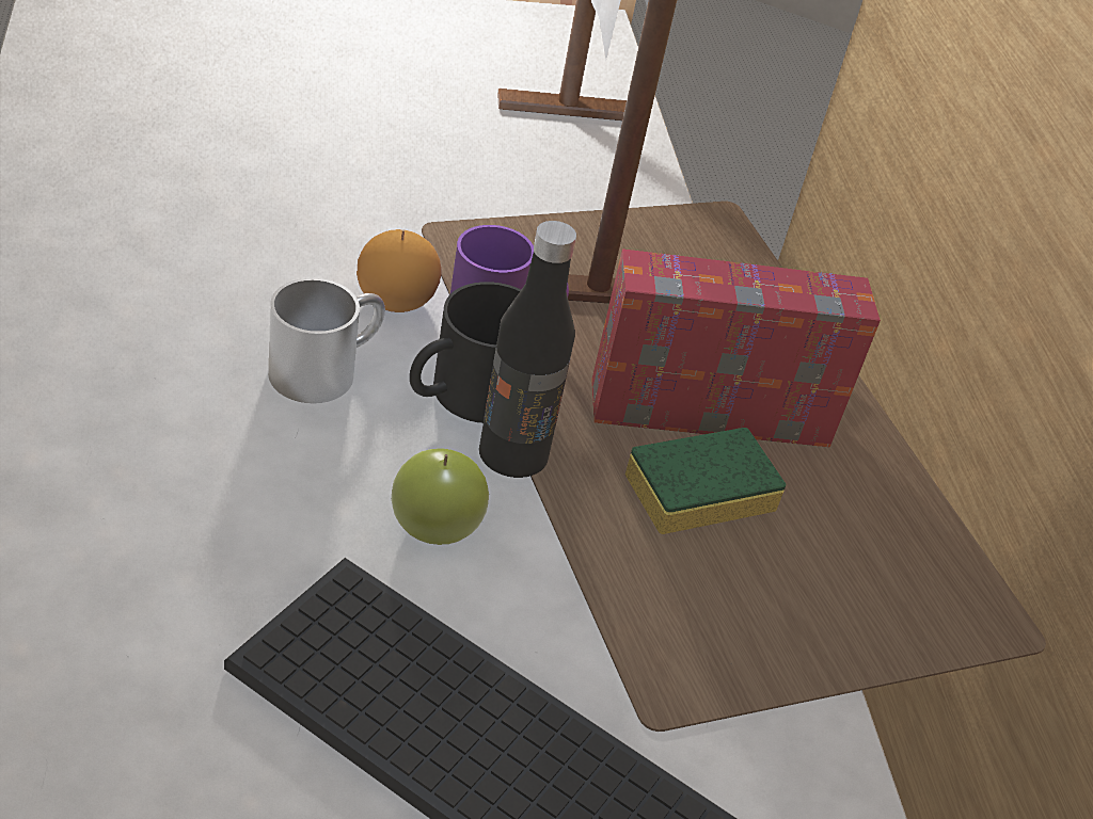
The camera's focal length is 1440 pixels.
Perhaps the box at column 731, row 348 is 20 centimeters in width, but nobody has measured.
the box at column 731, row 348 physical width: 15 centimeters
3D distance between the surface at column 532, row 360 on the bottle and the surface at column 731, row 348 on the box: 19 centimeters
